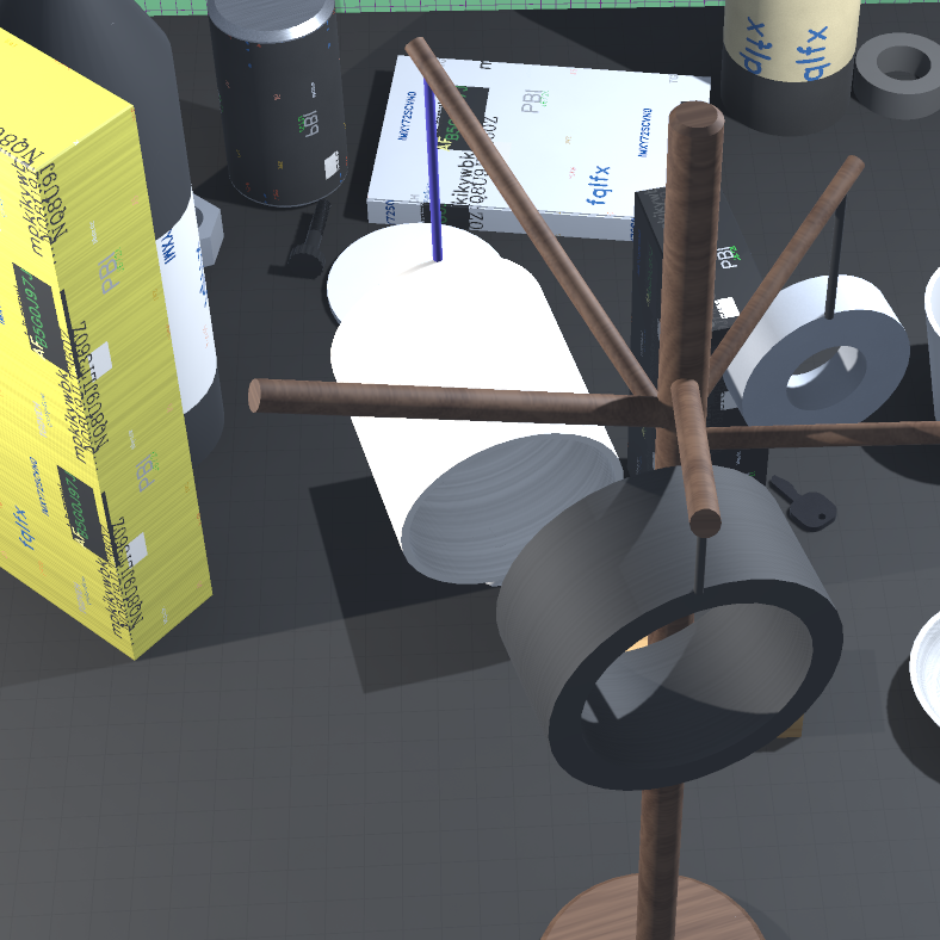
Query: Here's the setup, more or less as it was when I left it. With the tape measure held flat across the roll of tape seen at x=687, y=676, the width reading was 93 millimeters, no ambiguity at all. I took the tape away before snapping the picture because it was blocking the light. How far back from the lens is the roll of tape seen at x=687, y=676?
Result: about 821 millimeters
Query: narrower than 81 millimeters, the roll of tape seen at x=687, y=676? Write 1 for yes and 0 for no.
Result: 0
